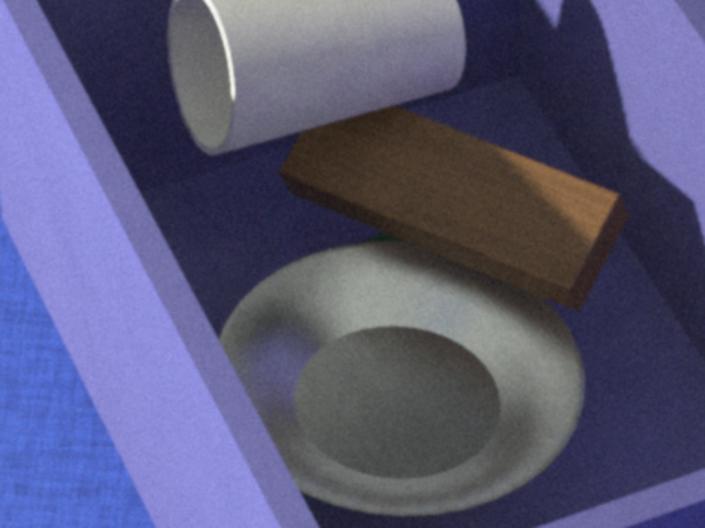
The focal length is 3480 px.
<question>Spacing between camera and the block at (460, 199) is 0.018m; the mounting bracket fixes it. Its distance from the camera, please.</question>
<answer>That 0.018m doesn't fit this picture. I'd estimate 1.45m.</answer>
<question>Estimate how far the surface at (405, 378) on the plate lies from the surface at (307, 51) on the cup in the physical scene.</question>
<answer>0.14m</answer>
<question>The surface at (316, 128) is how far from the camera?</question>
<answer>1.48m</answer>
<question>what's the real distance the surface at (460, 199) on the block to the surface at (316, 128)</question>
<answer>0.07m</answer>
